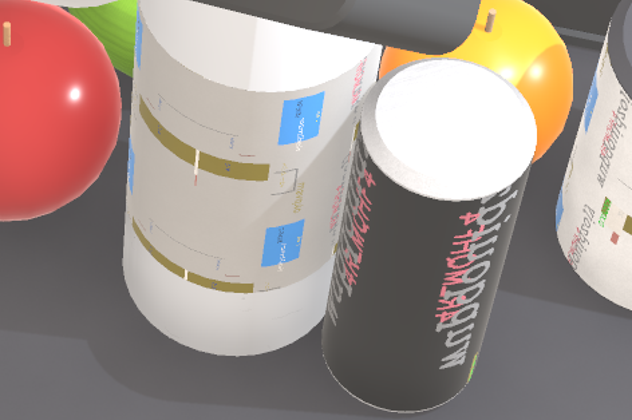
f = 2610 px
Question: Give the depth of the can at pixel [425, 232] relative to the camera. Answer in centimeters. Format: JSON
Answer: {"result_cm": 78.6}

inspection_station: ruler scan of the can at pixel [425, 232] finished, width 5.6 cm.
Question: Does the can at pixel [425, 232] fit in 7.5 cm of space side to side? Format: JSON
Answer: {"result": true}

